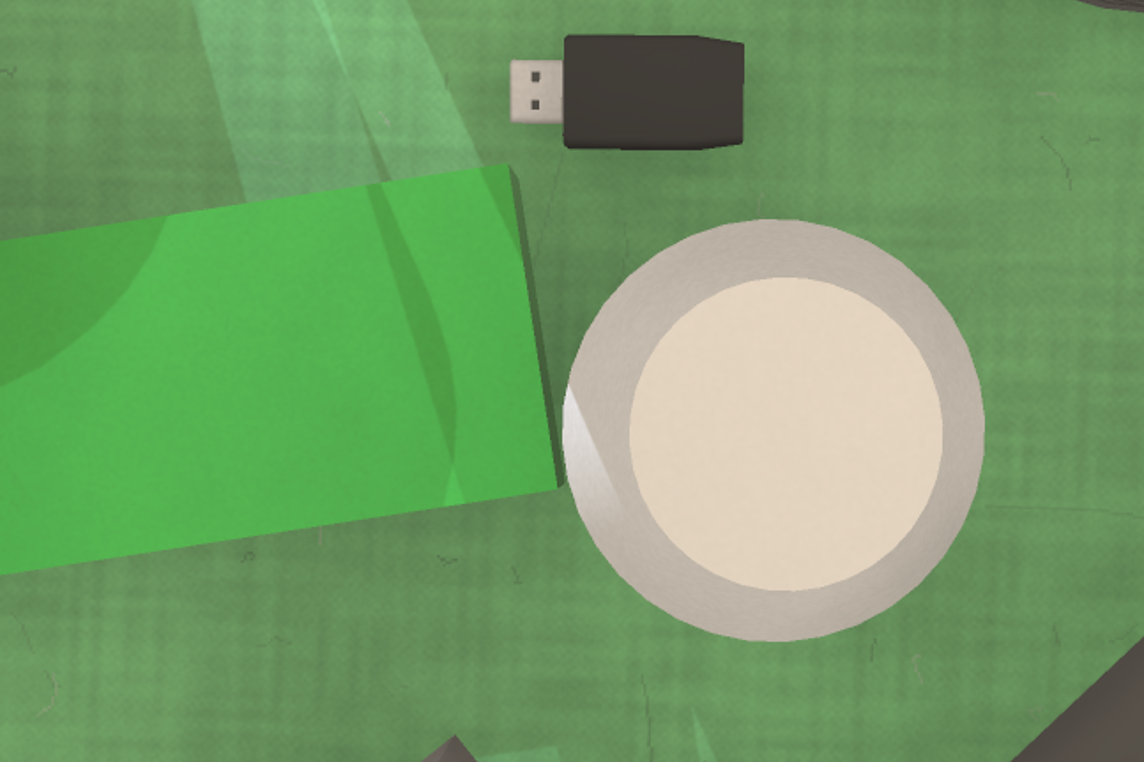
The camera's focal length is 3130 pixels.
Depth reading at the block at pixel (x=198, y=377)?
~38.2 centimeters
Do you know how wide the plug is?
~1.5 centimeters
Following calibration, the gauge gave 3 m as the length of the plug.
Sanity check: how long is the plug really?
About 3 centimeters, going by the photo. Is 3 m a typo?
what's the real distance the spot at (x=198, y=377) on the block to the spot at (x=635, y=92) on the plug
~6.8 centimeters
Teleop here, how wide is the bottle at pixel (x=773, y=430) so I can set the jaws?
~4.4 centimeters
